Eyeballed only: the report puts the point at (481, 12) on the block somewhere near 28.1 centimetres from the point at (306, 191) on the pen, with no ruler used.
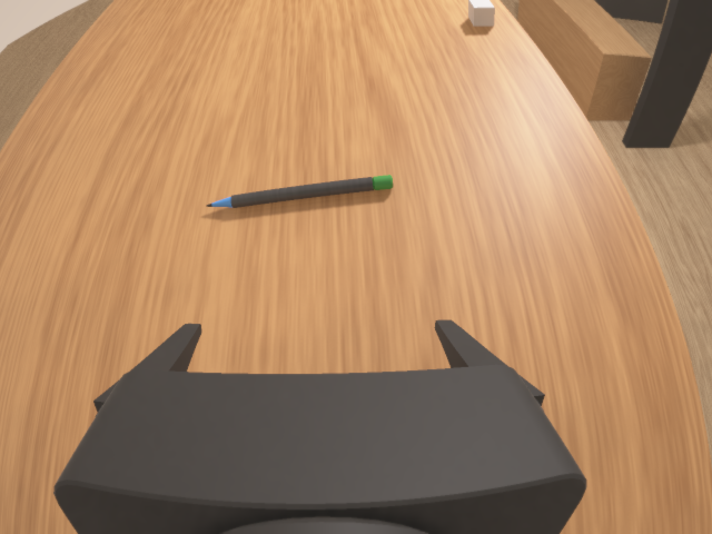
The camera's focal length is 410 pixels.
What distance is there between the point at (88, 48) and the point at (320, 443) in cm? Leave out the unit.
66.7
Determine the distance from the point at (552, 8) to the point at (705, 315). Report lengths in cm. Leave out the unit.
124.5
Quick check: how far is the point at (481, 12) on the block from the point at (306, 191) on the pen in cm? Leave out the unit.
25.1
